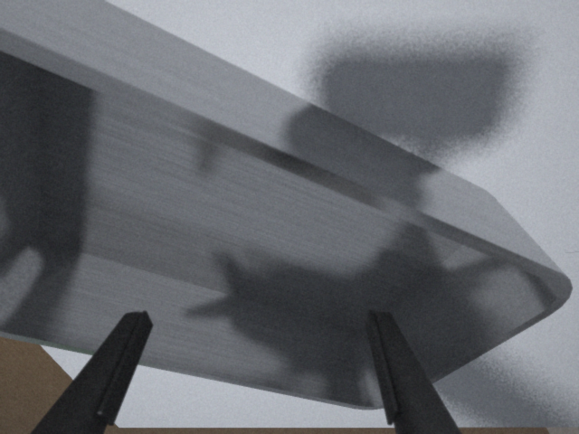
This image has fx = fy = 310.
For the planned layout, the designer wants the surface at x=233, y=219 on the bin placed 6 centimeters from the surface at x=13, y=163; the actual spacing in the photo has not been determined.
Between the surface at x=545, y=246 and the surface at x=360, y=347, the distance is 12.5 centimeters.
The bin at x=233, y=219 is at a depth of 15.7 centimeters.
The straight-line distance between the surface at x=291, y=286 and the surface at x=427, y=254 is 8.1 centimeters.
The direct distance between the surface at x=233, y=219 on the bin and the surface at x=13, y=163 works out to 9 centimeters.
